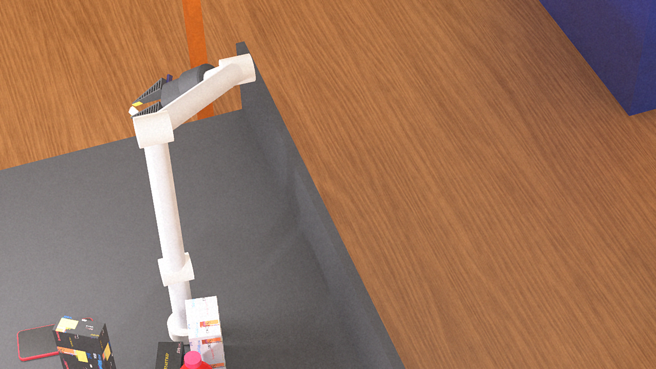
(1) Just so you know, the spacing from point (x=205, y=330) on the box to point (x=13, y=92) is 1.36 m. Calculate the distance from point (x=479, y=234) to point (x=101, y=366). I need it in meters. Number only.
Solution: 1.04
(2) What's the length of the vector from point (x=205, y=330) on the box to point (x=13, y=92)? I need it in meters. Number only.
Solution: 1.36
